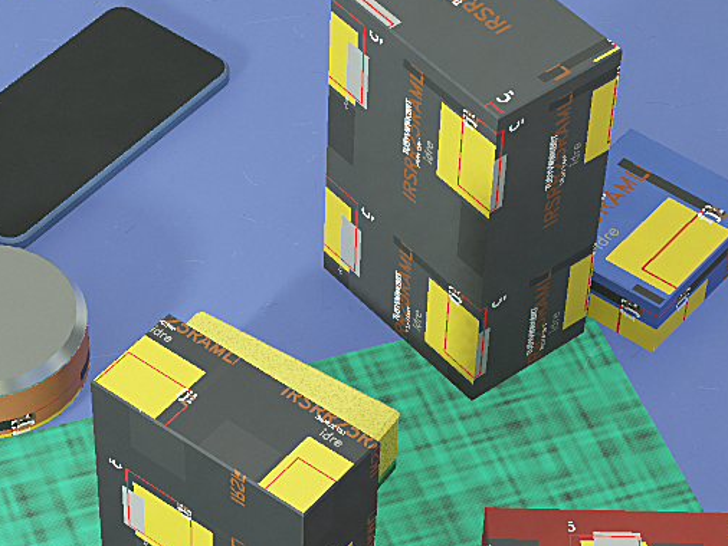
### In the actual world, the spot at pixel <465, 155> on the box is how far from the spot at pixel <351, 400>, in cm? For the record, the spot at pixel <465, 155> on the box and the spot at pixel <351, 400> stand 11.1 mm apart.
I think there's been a mix-up: it looks like 11.1cm, not 11.1 mm.

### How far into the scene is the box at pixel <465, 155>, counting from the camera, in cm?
approx. 101.9cm

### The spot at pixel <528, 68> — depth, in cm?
approx. 100.8cm

